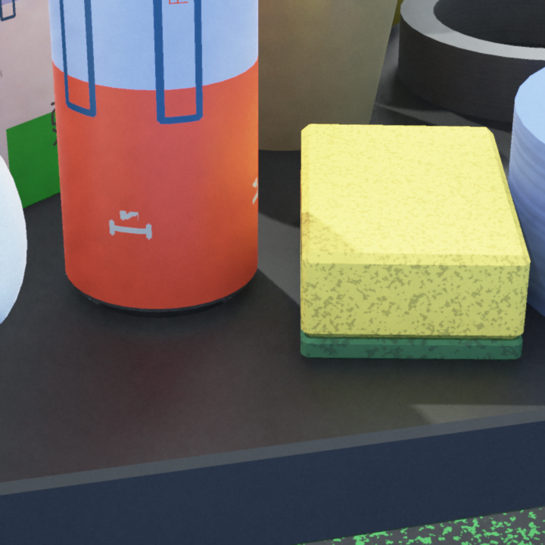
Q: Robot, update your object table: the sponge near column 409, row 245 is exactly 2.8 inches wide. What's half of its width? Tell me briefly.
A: Going by the figure you gave, it's 1.4 inches.
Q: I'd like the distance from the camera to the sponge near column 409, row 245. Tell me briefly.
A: 18.8 inches from the camera.
